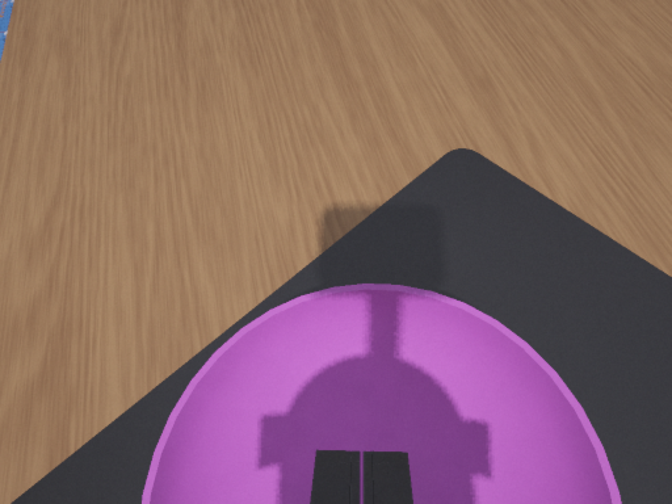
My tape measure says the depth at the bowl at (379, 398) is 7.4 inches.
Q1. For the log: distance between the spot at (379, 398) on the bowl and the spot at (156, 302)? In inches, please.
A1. 4.4 inches.

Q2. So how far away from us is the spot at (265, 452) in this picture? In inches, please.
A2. 7 inches.

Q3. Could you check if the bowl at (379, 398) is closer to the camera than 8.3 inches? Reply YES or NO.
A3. YES.

